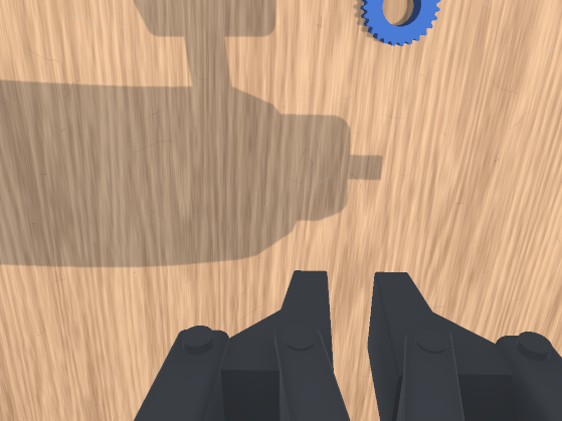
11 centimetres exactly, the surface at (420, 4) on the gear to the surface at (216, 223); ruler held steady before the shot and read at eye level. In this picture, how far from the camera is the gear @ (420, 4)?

14.1 centimetres

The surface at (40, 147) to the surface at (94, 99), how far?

3 centimetres

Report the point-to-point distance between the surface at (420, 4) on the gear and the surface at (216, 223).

11 centimetres

